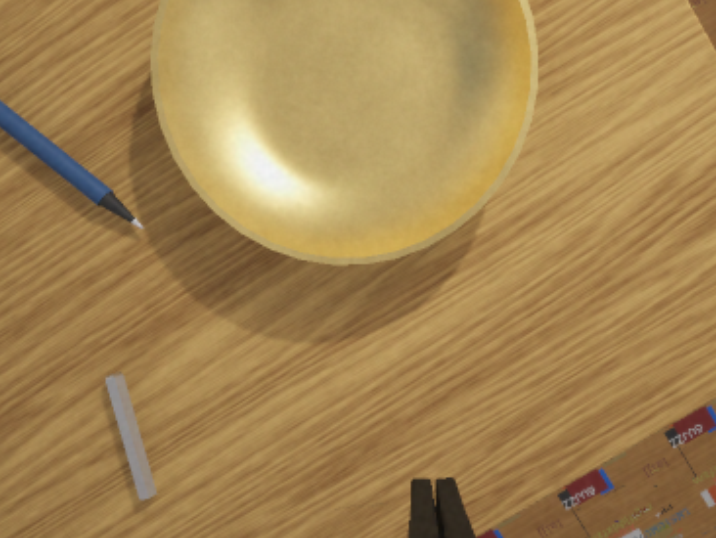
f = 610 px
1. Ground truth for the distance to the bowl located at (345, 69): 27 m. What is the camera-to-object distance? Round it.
Roughly 27 centimeters. The 27 m figure must have the wrong number or unit.
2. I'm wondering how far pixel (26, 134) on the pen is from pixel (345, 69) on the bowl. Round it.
Approximately 14 centimeters.
